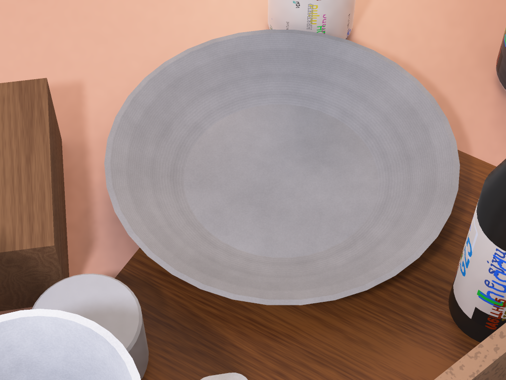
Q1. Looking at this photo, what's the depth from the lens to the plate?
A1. 53.3 centimetres

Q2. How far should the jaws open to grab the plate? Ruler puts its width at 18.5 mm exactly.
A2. Roughly 18.5 centimetres. The 18.5 mm figure must have the wrong number or unit.

